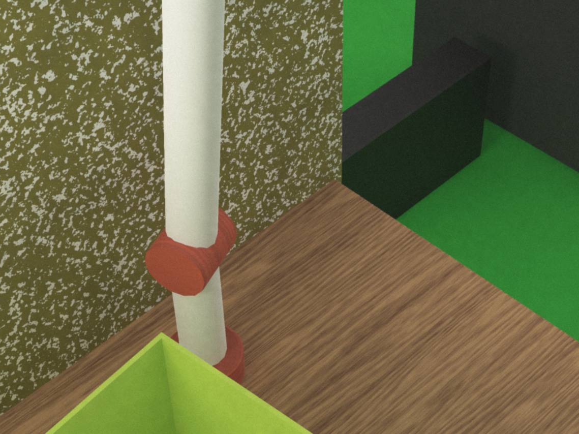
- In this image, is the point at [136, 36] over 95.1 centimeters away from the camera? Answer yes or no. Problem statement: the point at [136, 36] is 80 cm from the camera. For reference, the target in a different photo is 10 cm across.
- no
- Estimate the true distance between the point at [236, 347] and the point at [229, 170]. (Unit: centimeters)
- 14 centimeters
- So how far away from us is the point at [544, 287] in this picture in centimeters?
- 176.5 centimeters
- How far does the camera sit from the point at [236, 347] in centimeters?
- 90.5 centimeters
